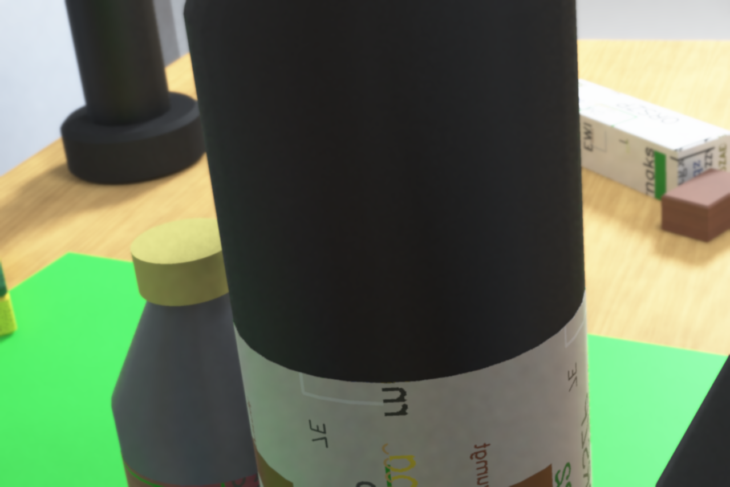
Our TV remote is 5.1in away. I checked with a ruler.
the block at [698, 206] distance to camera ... 26.4in
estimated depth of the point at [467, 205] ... 10.5in
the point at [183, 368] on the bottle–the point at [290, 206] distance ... 4in
